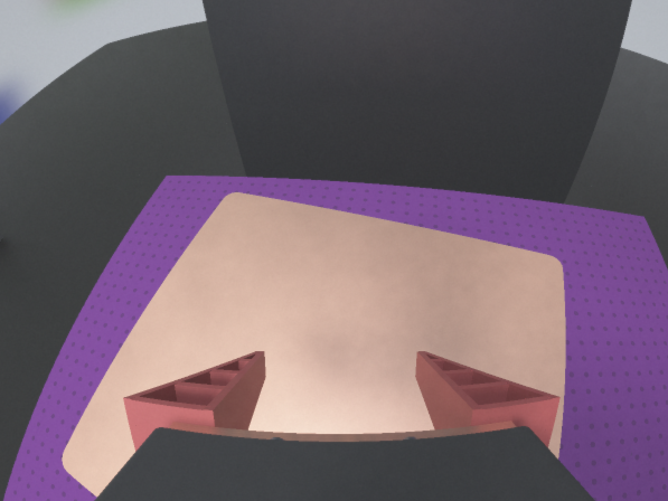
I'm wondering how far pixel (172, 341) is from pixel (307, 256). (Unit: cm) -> 14.1 centimetres
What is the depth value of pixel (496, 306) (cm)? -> 28.1 centimetres
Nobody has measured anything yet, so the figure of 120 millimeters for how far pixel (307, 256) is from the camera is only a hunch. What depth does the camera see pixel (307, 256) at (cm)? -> 33.1 centimetres
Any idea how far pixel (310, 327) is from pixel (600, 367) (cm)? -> 24.3 centimetres
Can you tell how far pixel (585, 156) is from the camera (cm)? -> 157.9 centimetres
